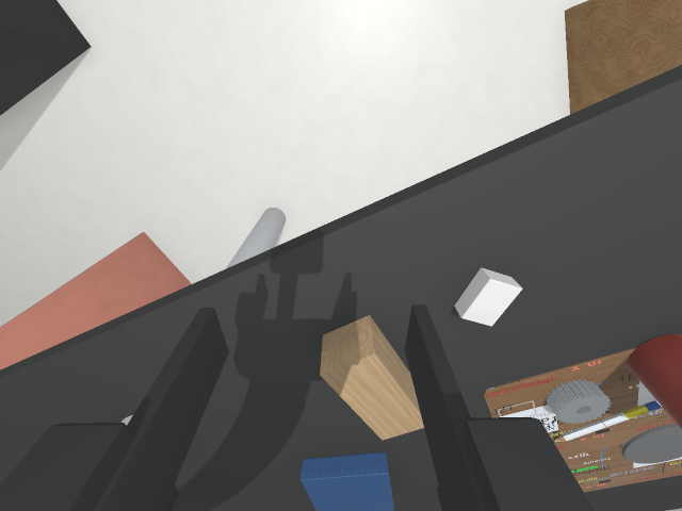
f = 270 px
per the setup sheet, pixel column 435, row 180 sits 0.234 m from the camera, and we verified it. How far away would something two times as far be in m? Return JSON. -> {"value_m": 0.468}
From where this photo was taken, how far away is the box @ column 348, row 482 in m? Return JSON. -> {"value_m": 0.417}
